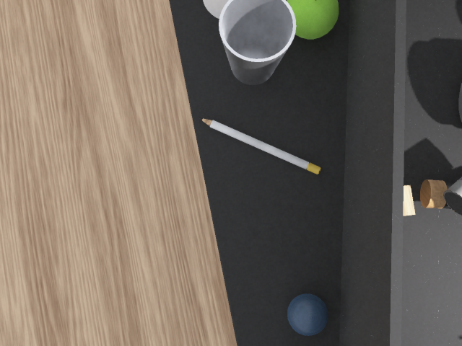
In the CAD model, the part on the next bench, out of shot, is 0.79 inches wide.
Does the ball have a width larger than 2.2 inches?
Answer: No.
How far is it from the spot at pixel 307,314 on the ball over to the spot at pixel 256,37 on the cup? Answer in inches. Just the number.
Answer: 12.2
